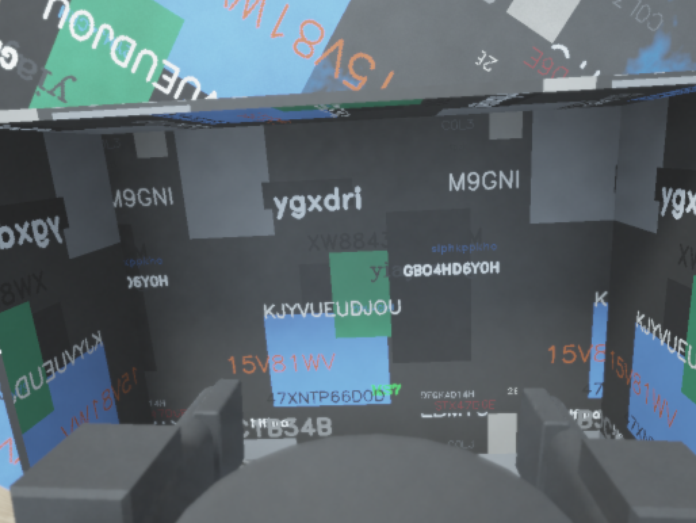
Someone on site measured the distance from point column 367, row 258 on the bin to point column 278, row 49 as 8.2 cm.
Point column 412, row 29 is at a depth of 16.6 cm.
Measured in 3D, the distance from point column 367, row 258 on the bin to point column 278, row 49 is 8.2 cm.
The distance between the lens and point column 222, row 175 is 18.2 cm.
